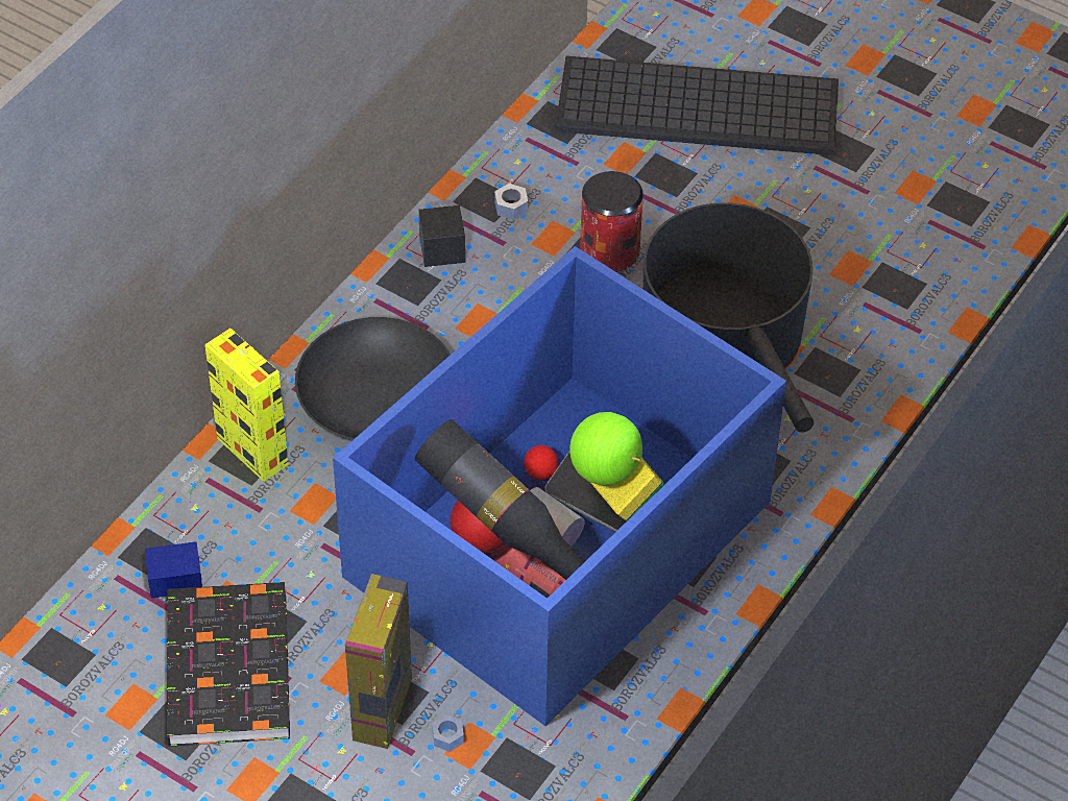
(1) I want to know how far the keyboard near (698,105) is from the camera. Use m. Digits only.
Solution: 3.48
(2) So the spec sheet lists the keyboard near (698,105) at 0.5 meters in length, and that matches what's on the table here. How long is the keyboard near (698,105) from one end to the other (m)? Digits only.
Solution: 0.5
